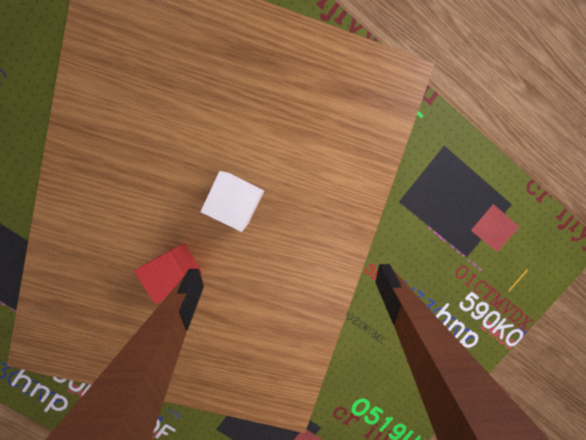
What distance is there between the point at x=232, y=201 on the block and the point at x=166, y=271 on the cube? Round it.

9 cm

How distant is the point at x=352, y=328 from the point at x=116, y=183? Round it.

28 cm

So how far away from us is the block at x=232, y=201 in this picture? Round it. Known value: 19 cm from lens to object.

19 cm

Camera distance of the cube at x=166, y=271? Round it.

20 cm

